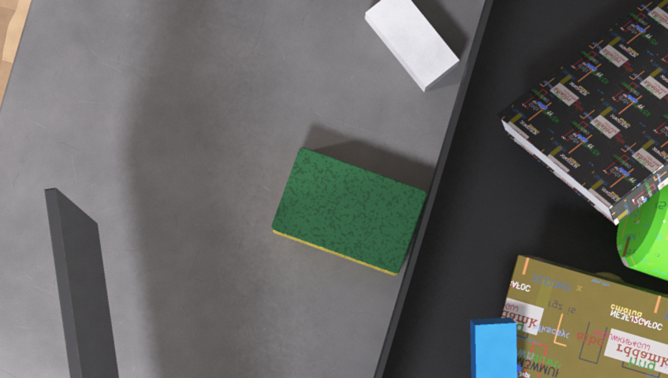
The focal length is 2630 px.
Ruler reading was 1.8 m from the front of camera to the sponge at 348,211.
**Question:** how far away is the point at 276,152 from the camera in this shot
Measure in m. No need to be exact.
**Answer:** around 1.8 m

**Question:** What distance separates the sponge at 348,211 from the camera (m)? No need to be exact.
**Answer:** 1.8 m

